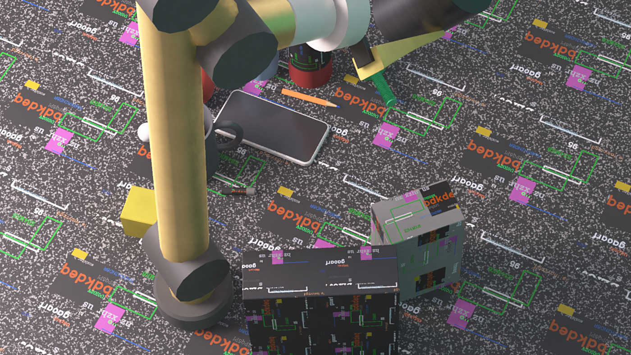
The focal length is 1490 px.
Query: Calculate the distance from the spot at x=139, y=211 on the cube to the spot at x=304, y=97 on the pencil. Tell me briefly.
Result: Estimated: 1 ft.
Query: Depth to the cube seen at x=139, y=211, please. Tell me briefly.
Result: That's 6 ft.
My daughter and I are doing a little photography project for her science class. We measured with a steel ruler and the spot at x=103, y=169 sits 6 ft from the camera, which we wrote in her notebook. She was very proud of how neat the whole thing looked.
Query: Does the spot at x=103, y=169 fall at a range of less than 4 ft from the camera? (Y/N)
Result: N
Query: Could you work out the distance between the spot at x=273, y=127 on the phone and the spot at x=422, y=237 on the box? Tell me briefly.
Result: 1 ft
